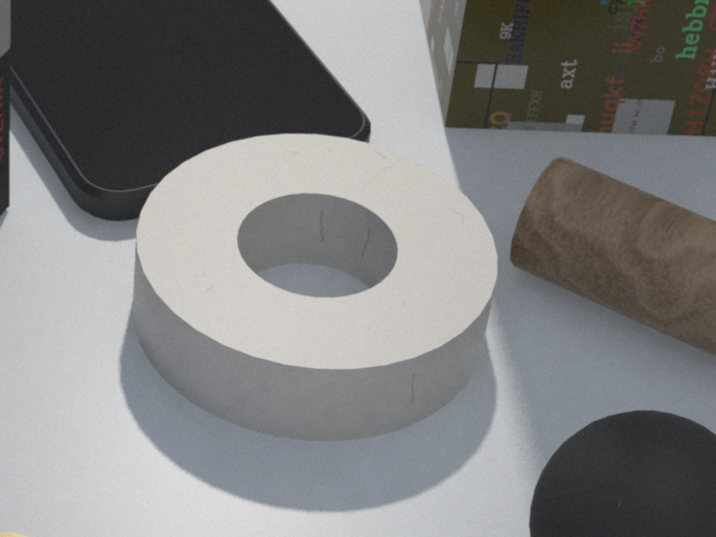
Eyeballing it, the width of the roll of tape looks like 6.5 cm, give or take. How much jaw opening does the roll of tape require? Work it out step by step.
Distance from the camera ≈ 40.9 cm
Edges: (135, 266), (489, 309)
Apparent size = √((489 − 135)² + (309 − 266)²) = 357 px
Focal length ≈ 2110 px
True size = distance from the camera × apparent size / focal length = 40.9 × 357 / 2110 = 6.9 cm
